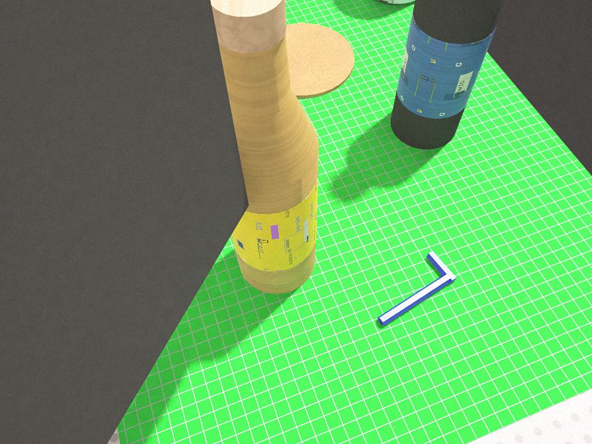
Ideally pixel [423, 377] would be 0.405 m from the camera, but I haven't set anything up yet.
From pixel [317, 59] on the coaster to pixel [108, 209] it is 0.39 m.
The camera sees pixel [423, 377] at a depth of 0.344 m.
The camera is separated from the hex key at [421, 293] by 0.368 m.
